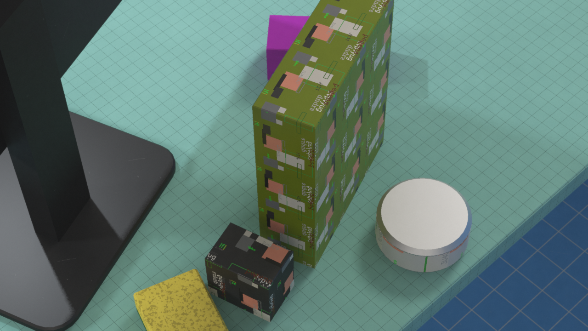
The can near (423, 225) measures 8.3 cm across.
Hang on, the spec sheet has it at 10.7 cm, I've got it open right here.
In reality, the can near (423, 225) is 10.7 cm wide.
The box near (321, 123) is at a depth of 117.9 cm.
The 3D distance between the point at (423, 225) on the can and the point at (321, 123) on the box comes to 23.3 cm.
